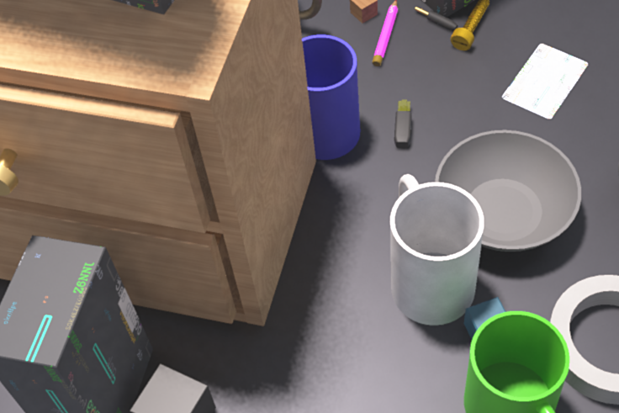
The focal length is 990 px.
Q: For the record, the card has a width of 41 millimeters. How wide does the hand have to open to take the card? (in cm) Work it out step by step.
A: Actual size = 4.1 cm (your figure)
Answer: 4.1 cm
